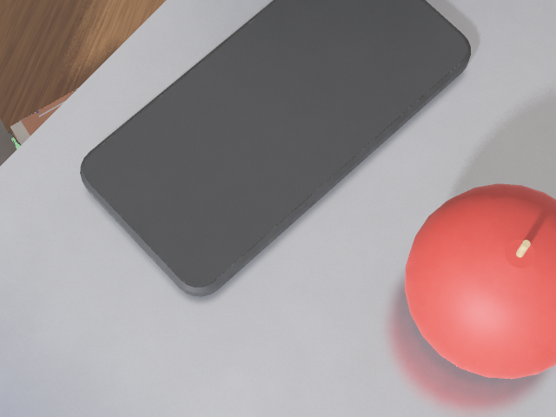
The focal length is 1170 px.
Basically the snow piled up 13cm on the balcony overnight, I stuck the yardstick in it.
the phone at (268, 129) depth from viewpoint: 44cm
